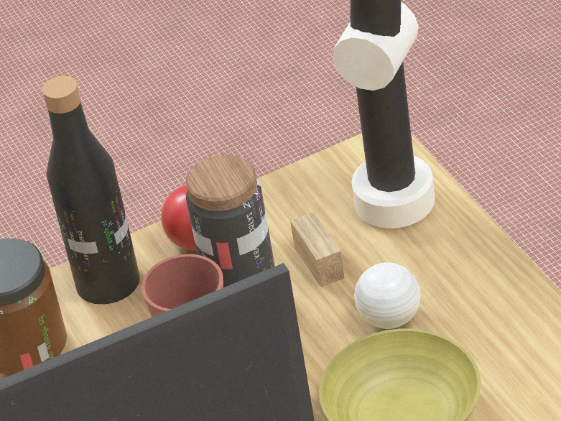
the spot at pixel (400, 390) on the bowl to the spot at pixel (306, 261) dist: 0.2m
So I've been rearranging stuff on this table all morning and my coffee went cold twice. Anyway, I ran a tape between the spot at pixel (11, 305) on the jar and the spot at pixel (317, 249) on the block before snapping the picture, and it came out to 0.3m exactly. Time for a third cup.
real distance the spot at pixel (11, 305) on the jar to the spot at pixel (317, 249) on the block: 0.3m
